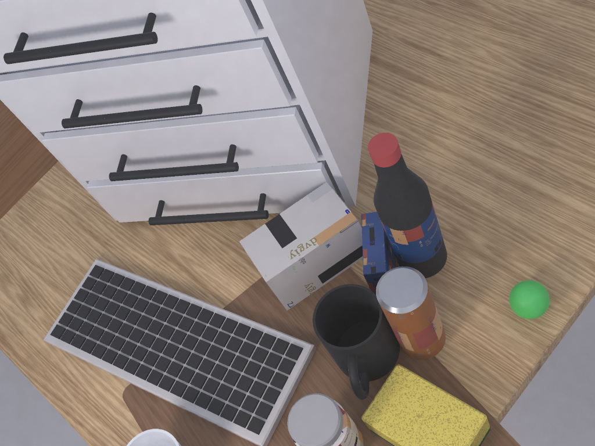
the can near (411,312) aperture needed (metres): 0.05
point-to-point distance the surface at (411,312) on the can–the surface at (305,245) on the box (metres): 0.18
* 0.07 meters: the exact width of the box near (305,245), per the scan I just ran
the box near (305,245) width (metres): 0.07
